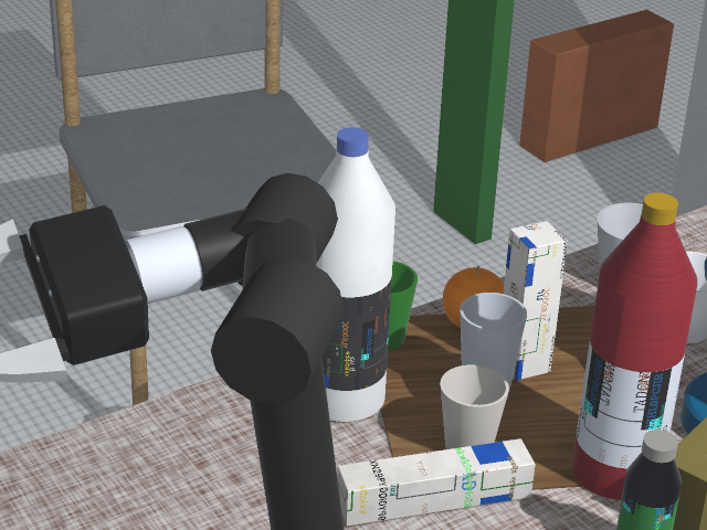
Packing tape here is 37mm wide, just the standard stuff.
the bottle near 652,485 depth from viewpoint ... 1359mm.
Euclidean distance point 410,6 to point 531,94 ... 884mm.
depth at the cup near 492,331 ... 1542mm.
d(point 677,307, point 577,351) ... 328mm.
